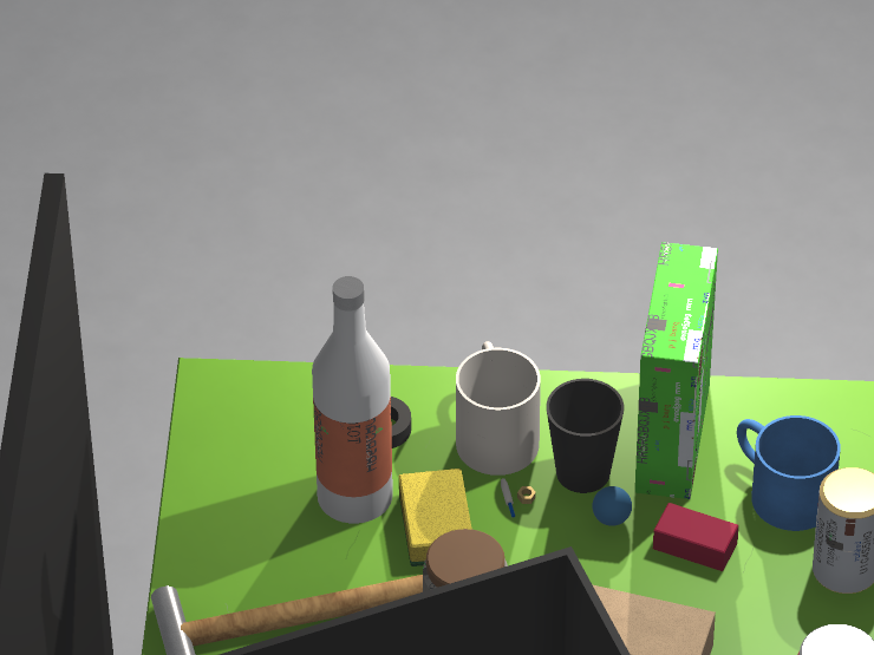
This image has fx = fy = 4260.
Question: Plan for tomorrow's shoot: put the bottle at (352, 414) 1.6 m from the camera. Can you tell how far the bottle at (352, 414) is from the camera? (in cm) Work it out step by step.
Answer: Actual size ≈ 7.5 cm
Edges: (313, 401), (389, 398)
Size in pixels = √((389 - 313)² + (401 - 398)²) = 76 px
Distance from the camera = focal length × actual size / size in pixels = 4260 × 7.5 / 76 = 420.4 cm
